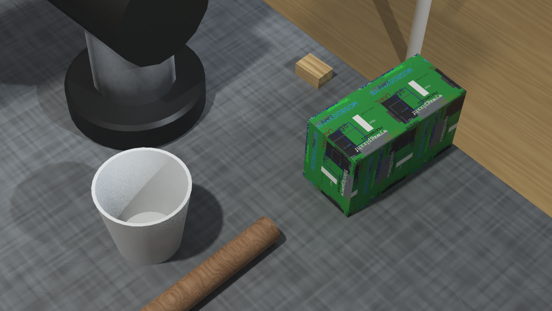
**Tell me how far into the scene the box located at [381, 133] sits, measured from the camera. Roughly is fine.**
Roughly 78 cm.

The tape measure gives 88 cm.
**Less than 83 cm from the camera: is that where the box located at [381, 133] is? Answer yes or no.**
No.

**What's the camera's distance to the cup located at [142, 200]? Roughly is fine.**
Roughly 91 cm.

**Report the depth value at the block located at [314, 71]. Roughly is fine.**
Roughly 104 cm.

